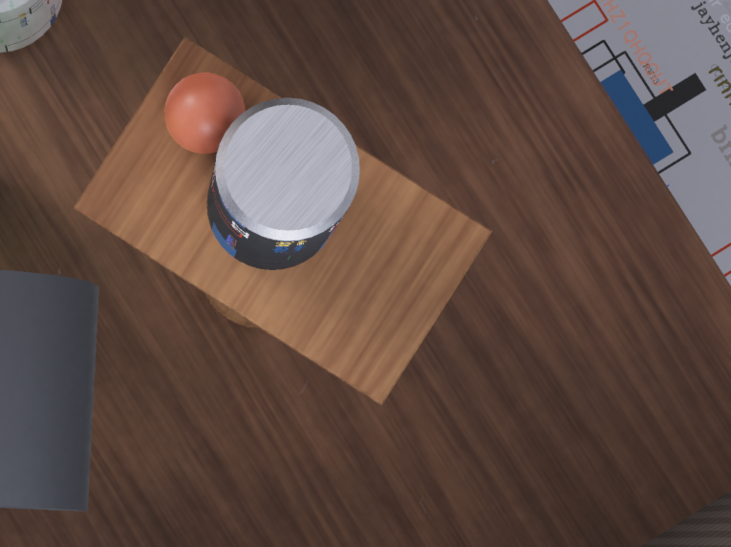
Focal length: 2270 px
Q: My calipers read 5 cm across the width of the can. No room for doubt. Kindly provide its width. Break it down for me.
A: True size = 5.0 cm (from the question)
Answer: 5.0 cm
